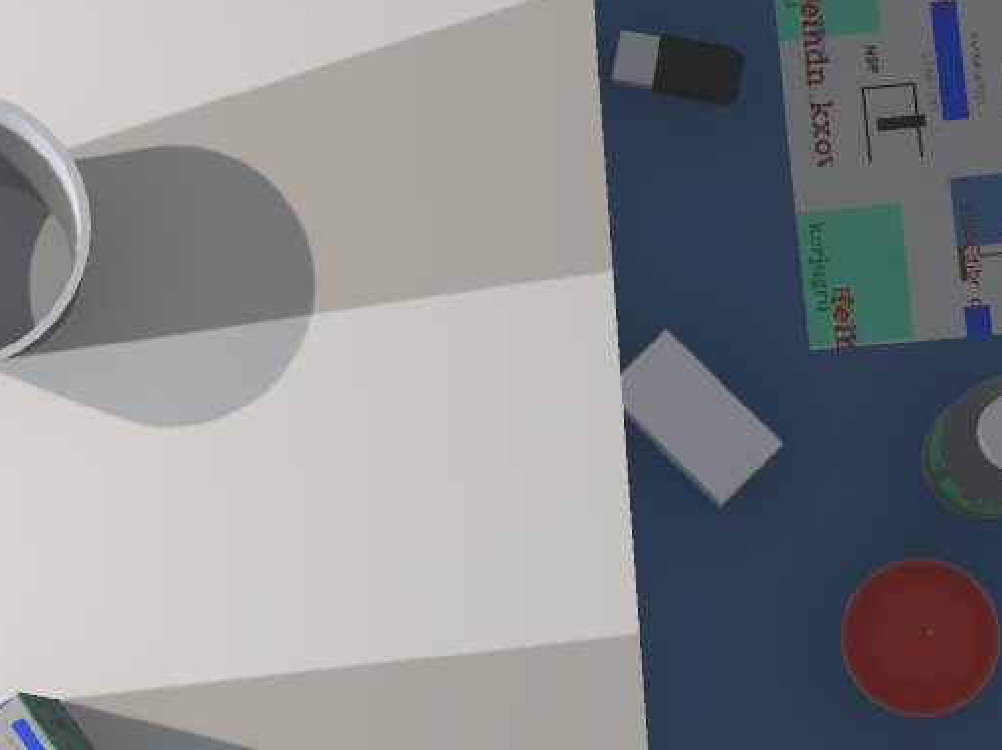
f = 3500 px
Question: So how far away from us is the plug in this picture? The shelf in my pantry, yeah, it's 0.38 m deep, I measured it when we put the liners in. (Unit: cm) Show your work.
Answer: Physical span ≈ 5.2 cm
Opposite edges: (618, 58), (740, 79)
Span in pixels = √((740 - 618)² + (79 - 58)²) = 124 px
Depth = focal length × physical span / span in pixels = 3500 × 5.2 / 124 = 146.8 cm
